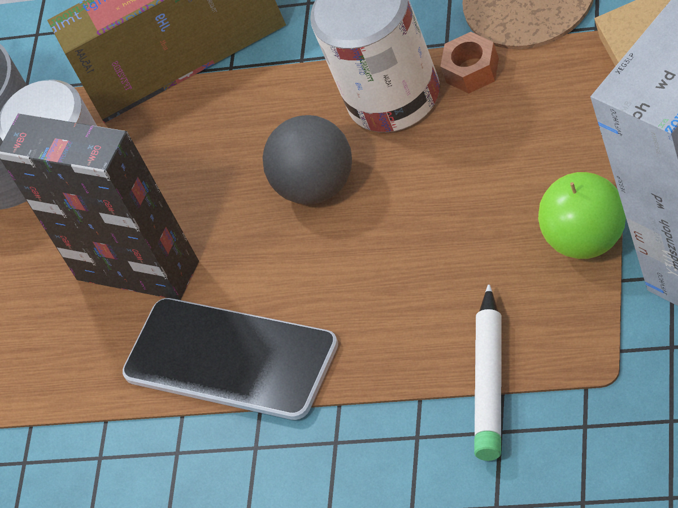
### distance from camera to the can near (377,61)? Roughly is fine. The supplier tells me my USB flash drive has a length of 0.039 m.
About 1.7 m.

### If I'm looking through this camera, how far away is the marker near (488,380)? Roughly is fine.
About 1.6 m.

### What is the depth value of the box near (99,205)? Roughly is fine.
About 1.7 m.

